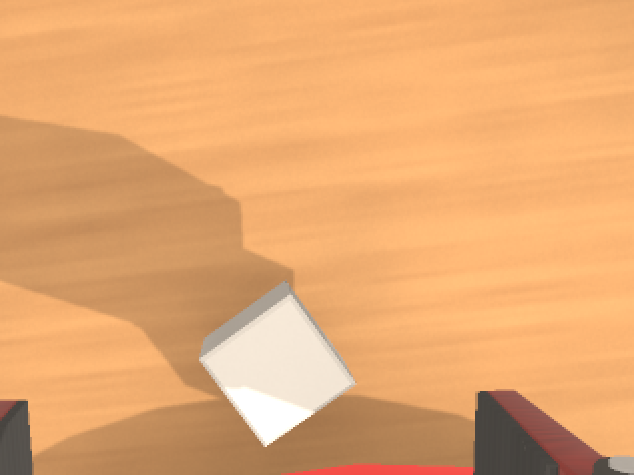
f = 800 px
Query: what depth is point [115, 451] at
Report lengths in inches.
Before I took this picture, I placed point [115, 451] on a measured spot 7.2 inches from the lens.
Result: 7.2 inches
